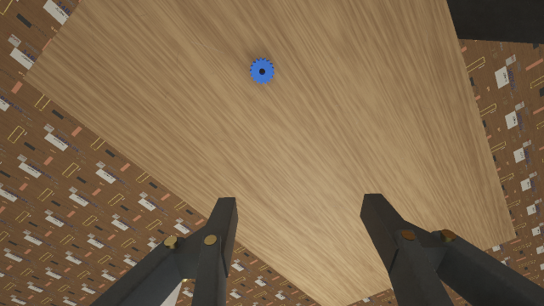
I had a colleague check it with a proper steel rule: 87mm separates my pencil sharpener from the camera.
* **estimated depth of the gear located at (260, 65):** 295mm
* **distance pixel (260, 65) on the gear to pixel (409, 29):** 201mm
